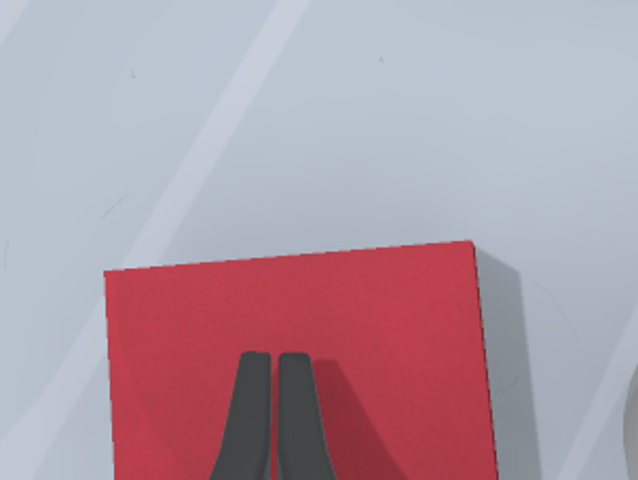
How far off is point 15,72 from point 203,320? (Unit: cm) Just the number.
8.5
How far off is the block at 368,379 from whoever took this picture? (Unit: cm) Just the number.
14.5
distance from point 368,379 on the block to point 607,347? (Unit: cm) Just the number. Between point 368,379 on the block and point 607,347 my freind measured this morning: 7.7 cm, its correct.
7.7
